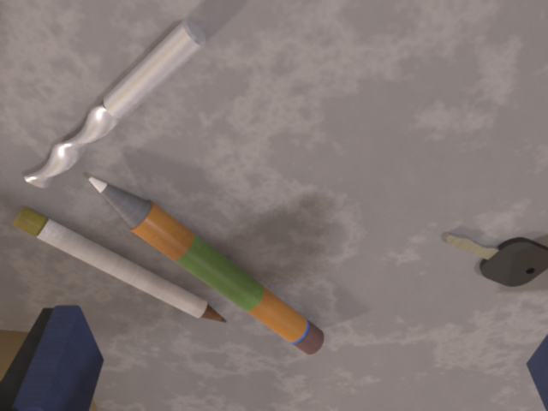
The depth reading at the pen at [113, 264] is 210 millimeters.
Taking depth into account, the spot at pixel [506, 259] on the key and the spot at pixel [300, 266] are 90 millimeters apart.
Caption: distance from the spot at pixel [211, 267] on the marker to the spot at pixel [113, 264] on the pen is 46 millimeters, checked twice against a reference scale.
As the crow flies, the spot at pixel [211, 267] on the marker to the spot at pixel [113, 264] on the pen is 46 millimeters.
